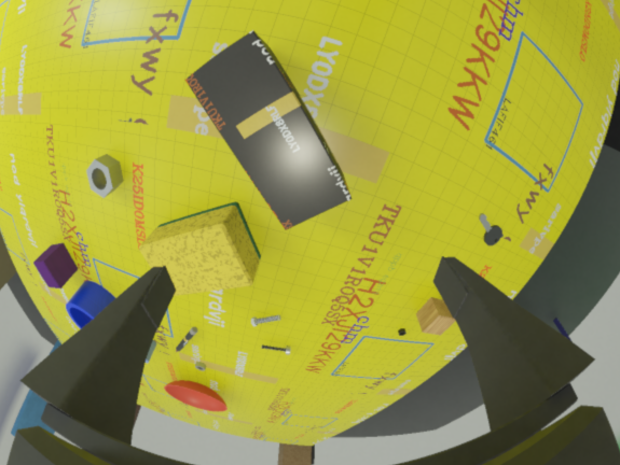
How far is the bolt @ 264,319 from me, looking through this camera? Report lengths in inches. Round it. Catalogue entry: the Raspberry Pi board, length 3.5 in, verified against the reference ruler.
approx. 10 in
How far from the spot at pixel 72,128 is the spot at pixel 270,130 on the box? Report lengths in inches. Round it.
approx. 9 in
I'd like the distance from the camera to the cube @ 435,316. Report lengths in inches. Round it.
approx. 9 in
